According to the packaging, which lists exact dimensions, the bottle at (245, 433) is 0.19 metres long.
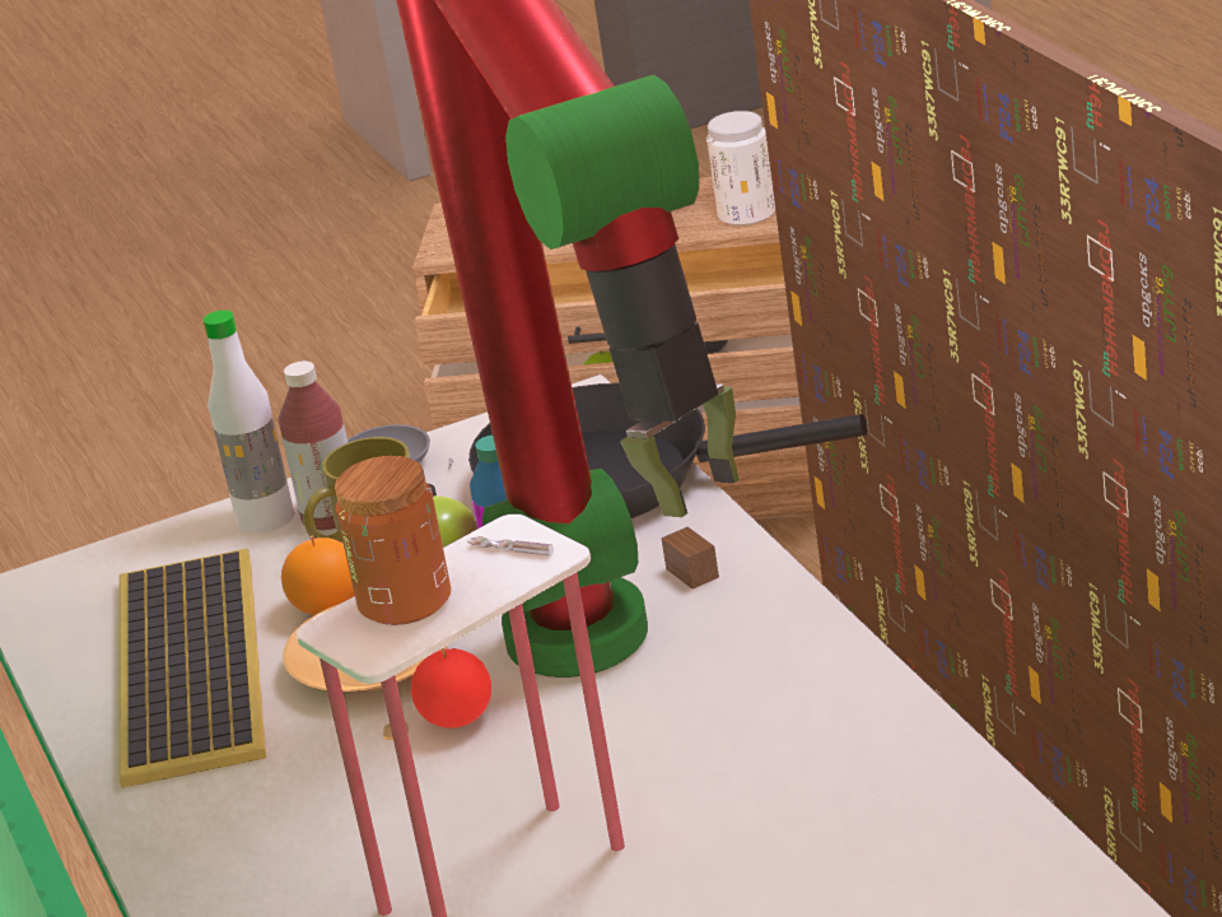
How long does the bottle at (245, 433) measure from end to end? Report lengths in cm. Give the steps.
Real size ≈ 19.0 cm (from the question)
No estimate is needed, so the answer is 19.0 cm.
